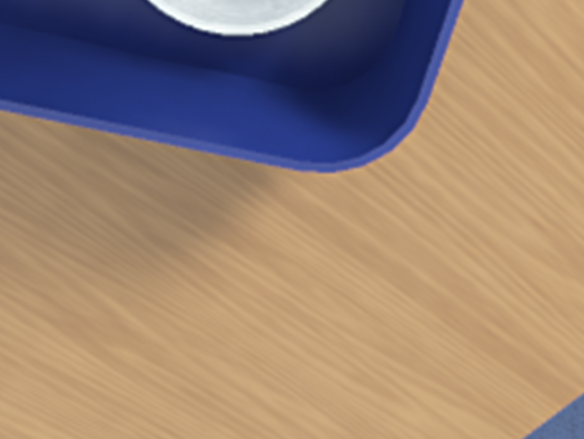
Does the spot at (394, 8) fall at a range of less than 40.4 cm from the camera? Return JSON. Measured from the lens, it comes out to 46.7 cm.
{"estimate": false}

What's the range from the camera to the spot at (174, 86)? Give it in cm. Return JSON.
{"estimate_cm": 45.4}

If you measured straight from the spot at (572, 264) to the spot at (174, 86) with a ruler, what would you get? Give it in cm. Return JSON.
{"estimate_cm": 28.2}

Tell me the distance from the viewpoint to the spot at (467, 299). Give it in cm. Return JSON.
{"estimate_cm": 57.9}

